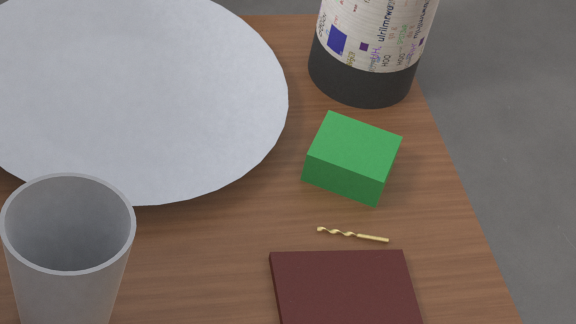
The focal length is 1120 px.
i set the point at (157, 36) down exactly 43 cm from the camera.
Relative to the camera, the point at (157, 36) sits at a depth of 43 cm.
